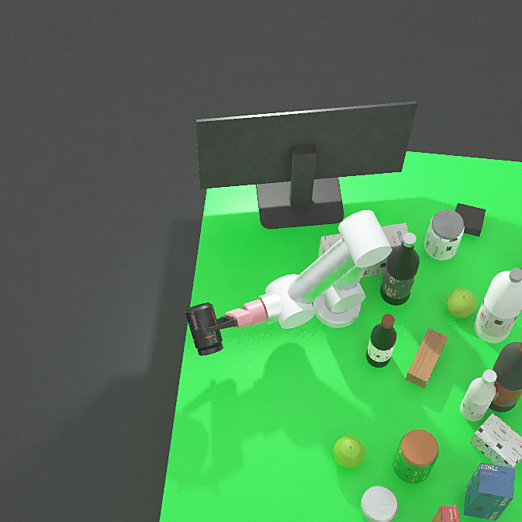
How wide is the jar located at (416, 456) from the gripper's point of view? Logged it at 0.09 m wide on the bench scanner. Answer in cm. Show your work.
True size = 9.0 cm (your figure)
No estimate is needed, so the answer is 9.0 cm.
